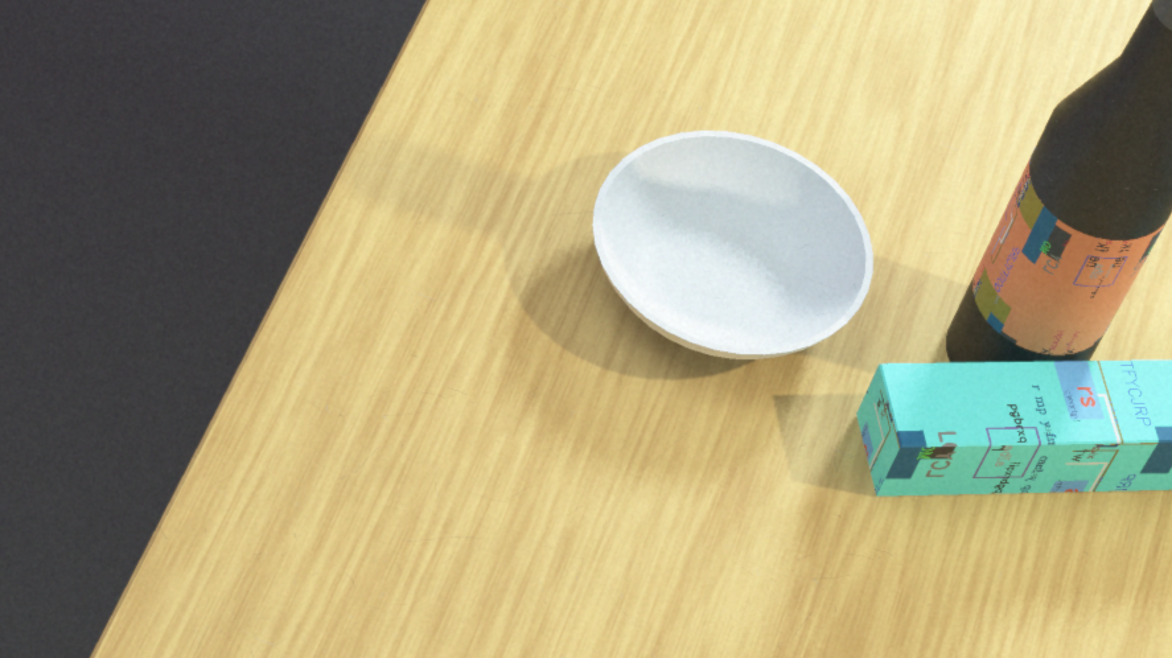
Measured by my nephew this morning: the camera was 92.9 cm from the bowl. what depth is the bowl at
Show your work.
Distance from the camera ~ 92.9 cm (as stated)
So the depth is 92.9 cm.
